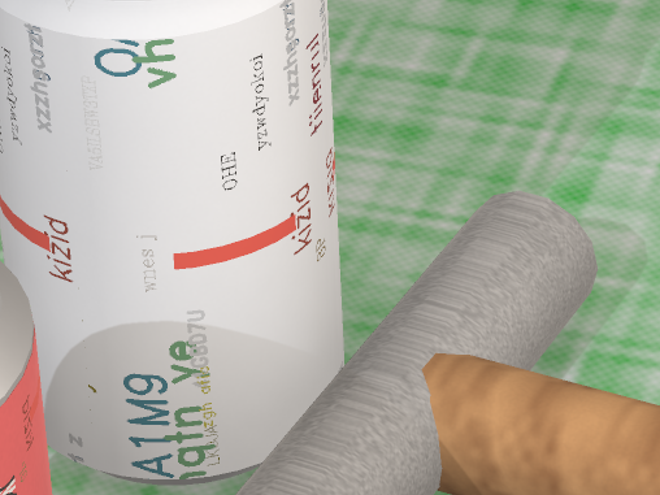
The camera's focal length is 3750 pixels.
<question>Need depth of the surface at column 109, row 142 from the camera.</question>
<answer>63.4 cm</answer>
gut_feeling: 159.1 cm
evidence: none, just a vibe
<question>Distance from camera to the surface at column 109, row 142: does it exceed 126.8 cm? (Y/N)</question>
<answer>N</answer>
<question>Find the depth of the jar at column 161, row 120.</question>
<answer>63.1 cm</answer>
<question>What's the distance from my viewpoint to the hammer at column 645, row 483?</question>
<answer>64.5 cm</answer>
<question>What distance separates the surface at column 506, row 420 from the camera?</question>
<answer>65.6 cm</answer>
